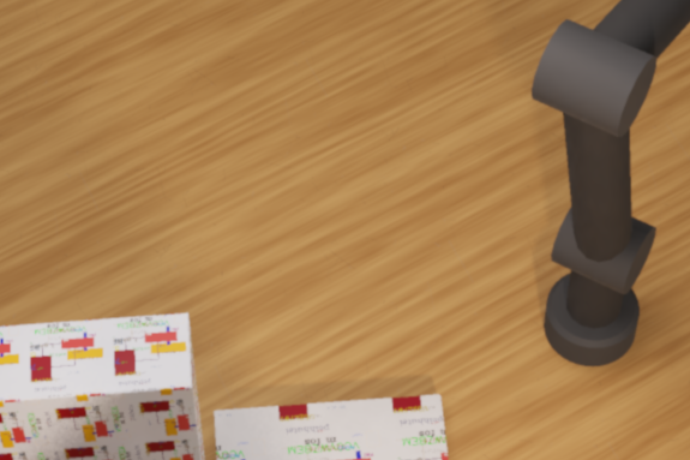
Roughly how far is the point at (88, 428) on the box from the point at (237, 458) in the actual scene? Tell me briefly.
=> About 0.18 m apart.
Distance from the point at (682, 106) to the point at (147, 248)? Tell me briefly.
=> I get 0.45 m.
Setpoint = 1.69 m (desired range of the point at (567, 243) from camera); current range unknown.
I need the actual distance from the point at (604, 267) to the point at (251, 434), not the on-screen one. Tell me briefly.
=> Approximately 0.28 m.
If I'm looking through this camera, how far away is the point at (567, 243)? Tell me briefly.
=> That's 1.6 m.
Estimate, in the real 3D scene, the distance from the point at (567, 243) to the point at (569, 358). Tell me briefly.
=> Around 0.13 m, point to point.
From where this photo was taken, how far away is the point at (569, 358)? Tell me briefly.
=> It's about 1.69 m away.
